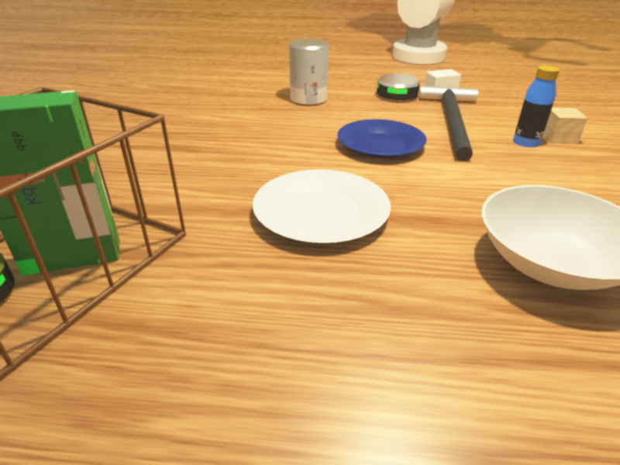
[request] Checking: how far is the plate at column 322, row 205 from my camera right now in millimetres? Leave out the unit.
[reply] 583
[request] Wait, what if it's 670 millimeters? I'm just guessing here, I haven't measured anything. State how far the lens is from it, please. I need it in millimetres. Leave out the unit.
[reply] 583
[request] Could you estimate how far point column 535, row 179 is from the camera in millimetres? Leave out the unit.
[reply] 652
